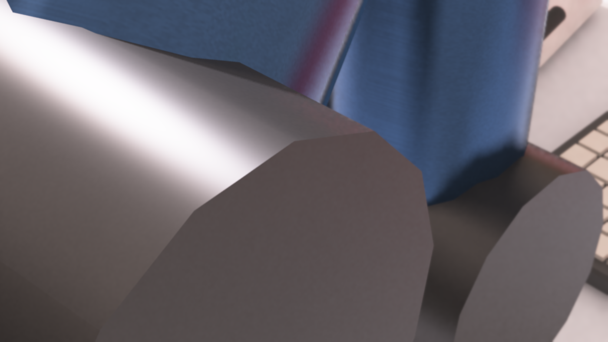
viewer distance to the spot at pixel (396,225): 0.282 m
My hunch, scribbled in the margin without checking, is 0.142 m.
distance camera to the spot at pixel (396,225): 0.282 m
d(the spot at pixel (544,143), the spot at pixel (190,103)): 0.677 m
